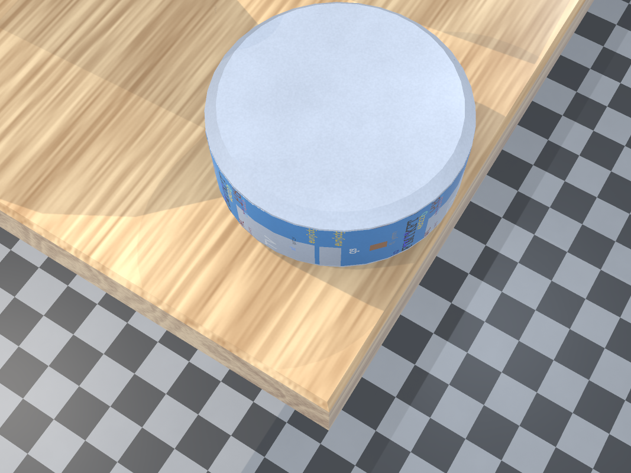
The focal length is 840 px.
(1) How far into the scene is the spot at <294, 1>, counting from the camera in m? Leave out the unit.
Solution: 0.322
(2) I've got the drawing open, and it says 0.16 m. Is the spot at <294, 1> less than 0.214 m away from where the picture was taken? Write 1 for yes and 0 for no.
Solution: 1
